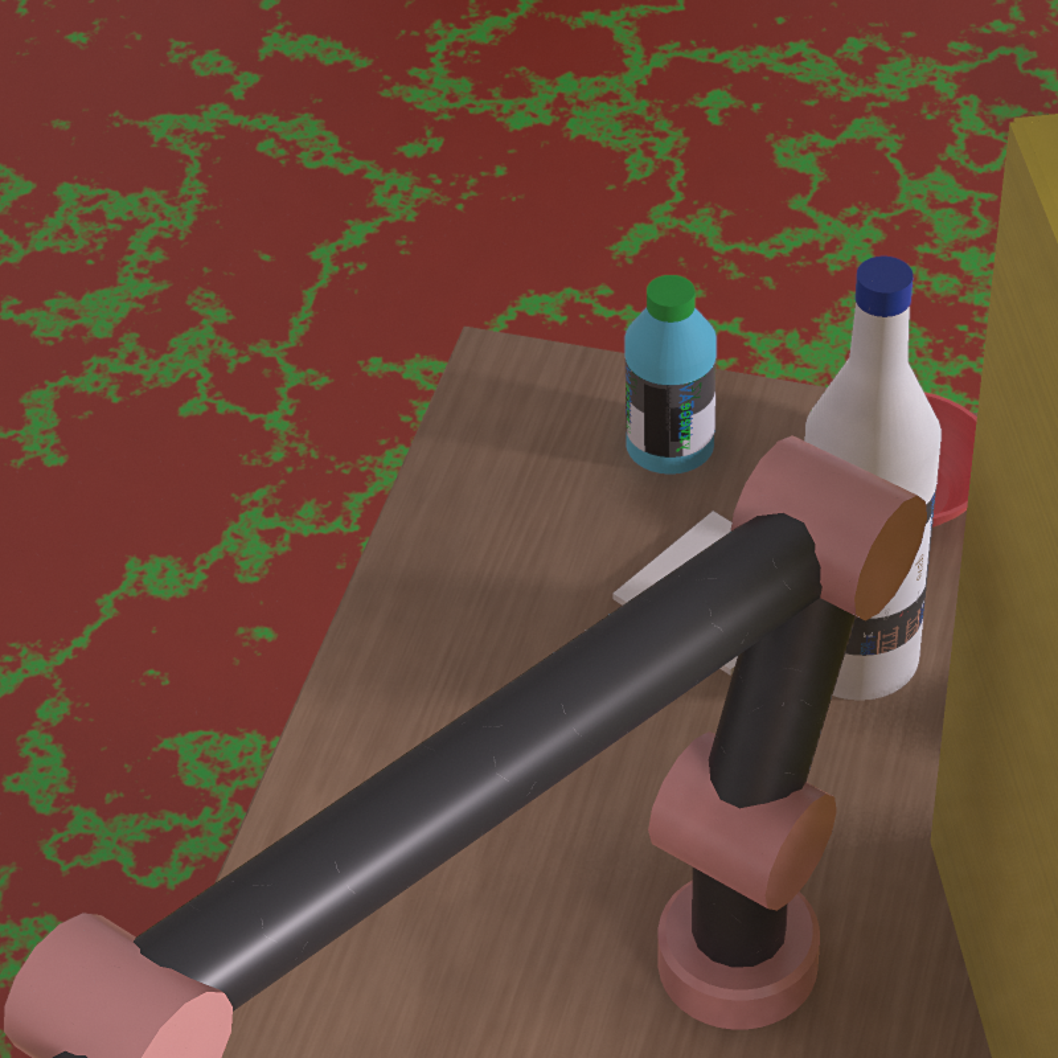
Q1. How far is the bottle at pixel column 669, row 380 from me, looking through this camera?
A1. around 1.77 m

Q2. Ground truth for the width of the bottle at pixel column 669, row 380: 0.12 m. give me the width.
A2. 0.12 m

